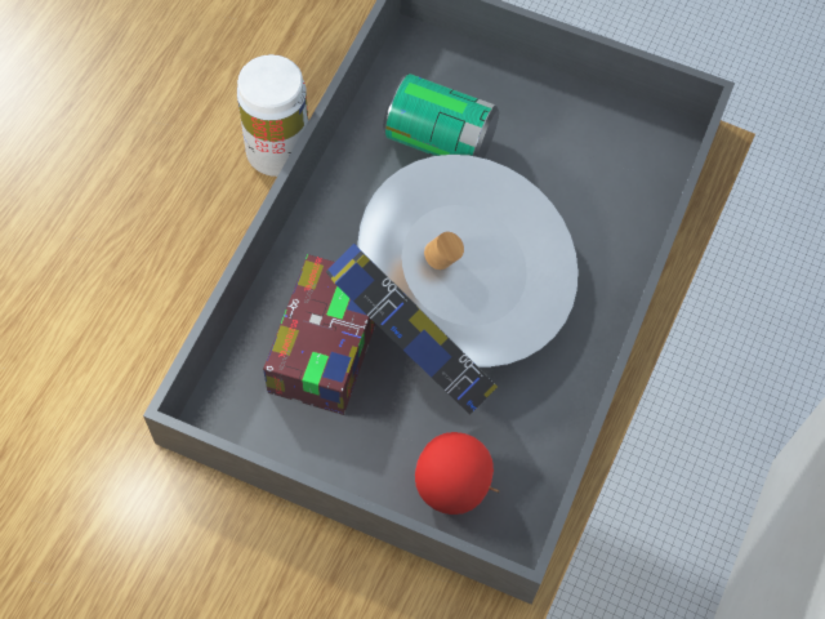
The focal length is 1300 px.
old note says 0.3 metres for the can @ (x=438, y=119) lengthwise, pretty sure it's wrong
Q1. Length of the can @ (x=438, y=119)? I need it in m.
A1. 0.12 metres.

